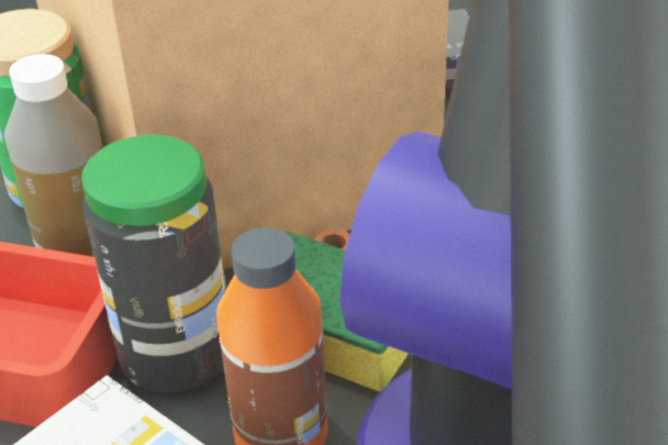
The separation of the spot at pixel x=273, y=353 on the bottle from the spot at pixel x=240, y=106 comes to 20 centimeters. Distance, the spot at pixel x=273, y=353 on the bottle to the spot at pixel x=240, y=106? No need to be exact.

20 centimeters

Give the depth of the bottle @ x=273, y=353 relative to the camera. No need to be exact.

62 centimeters

